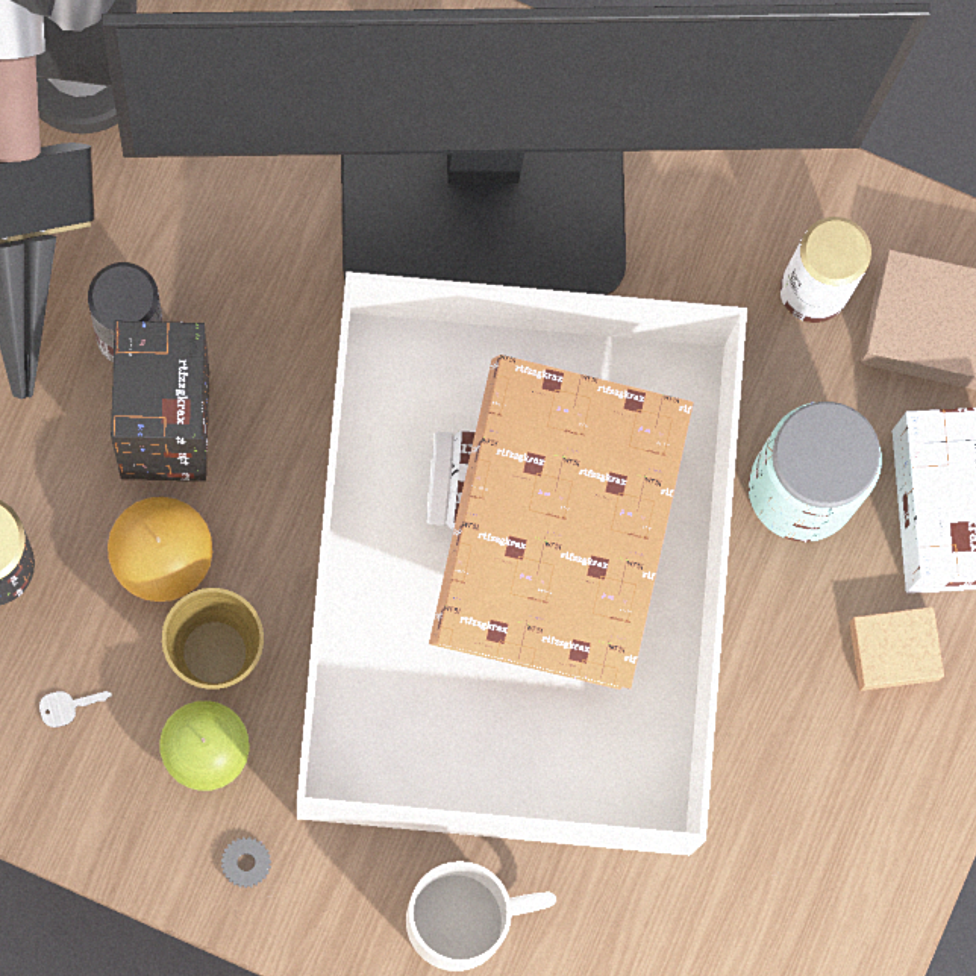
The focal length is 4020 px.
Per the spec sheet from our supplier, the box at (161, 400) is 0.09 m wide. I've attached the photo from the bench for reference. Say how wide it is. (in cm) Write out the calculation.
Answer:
Physical span = 9.0 cm (from the question)
So the width is 9.0 cm.
